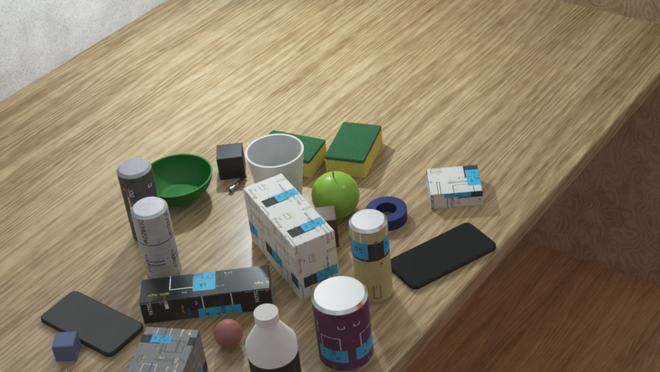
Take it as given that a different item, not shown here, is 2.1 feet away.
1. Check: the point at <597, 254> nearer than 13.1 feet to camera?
yes
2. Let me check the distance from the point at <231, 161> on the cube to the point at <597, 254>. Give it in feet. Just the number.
3.5
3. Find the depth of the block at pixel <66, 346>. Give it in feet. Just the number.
5
